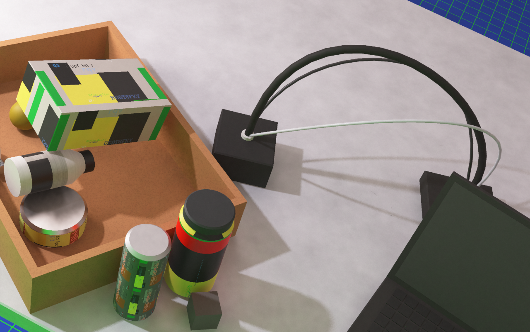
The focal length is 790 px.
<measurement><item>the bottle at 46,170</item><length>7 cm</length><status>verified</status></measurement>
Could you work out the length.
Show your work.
True span ≈ 7.0 cm, as given
Answer: 7.0 cm
